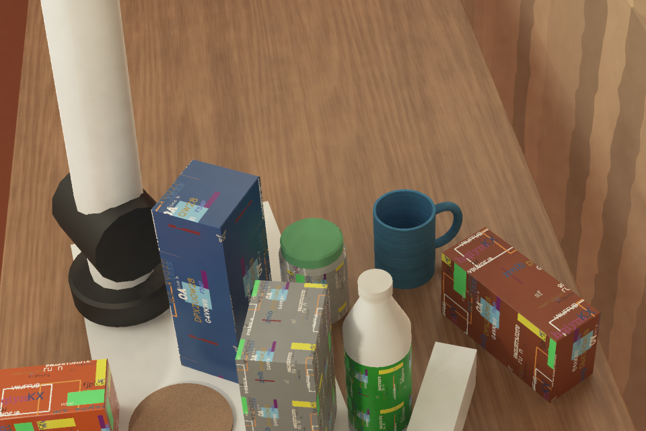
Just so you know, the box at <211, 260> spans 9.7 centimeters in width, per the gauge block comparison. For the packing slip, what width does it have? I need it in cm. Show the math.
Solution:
Real span: about 9.7 cm (from the question)
So the width is 9.7 cm.
